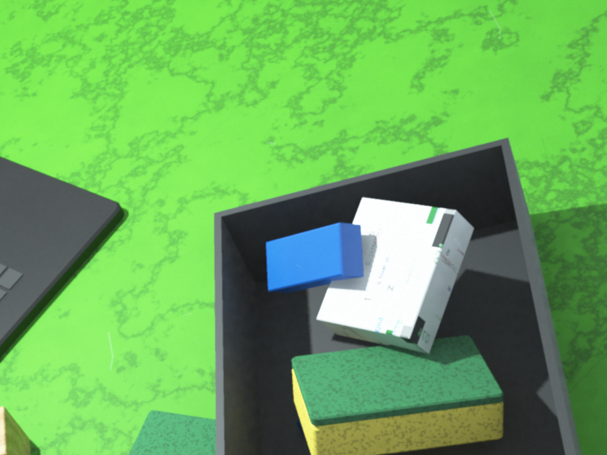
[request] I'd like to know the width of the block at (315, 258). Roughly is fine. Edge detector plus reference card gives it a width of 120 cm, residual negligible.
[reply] 120 cm can't be right. It looks like about 4 cm.
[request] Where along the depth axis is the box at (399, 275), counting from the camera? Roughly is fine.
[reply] 86 cm
